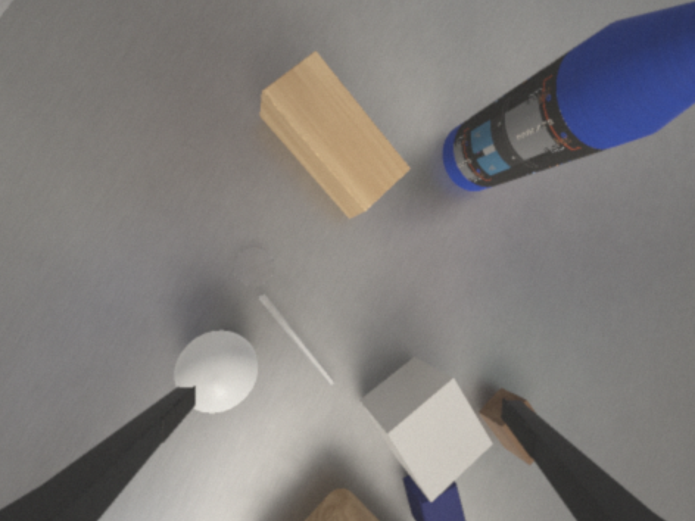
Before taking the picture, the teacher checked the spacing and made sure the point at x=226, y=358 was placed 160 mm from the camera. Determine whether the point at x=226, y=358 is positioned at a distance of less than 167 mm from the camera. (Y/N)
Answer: Y
